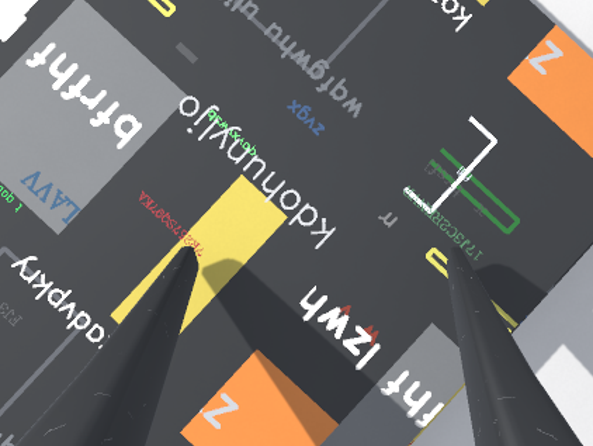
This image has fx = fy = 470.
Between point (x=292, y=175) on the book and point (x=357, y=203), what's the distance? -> 19 mm
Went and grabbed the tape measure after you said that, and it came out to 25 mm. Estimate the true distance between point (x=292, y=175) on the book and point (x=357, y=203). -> 25 mm
